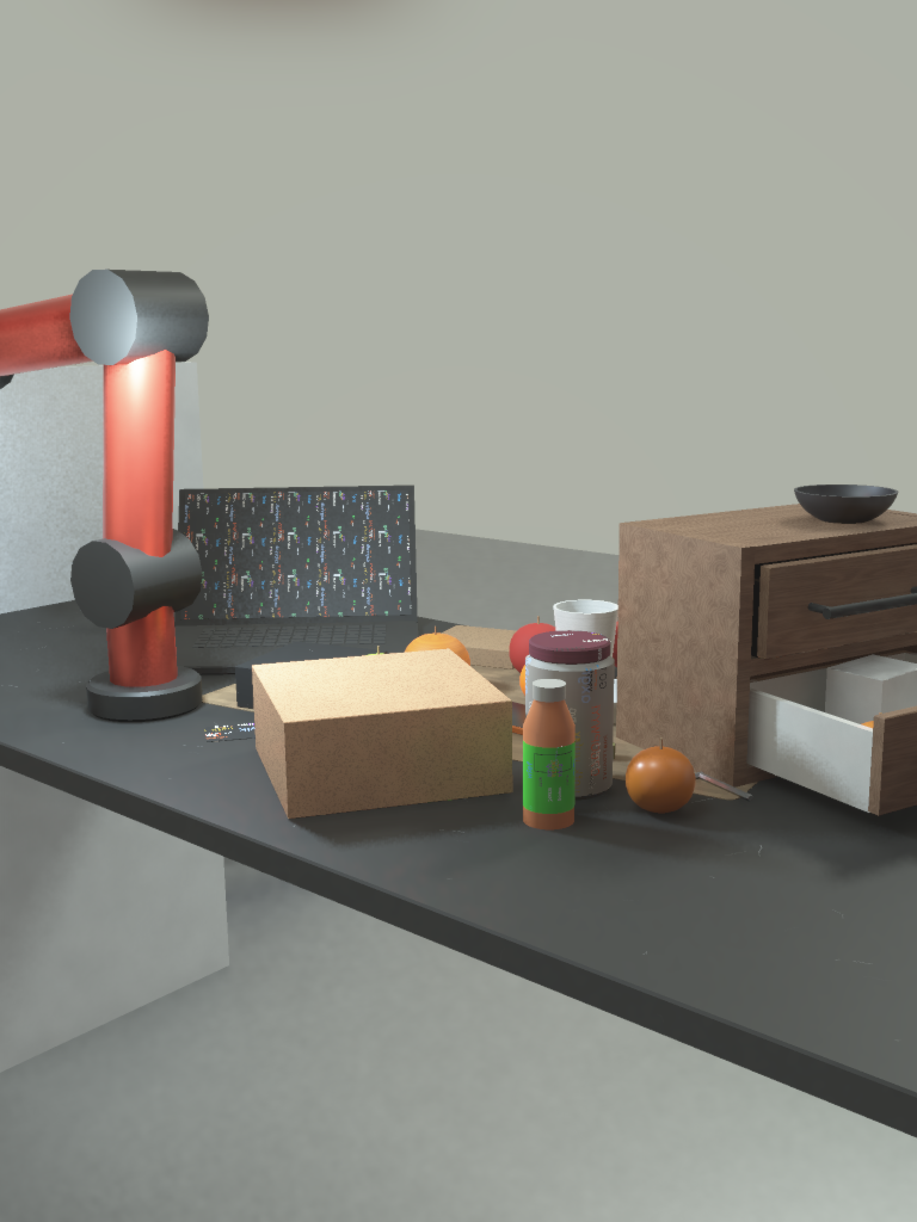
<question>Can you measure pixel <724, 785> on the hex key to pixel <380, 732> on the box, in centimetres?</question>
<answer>33.5</answer>
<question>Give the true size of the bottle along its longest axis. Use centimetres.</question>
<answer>13.4</answer>
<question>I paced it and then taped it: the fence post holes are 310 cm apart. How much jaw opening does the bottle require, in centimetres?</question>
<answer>4.5</answer>
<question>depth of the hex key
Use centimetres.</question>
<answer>124.1</answer>
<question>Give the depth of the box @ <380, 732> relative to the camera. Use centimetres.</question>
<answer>119</answer>
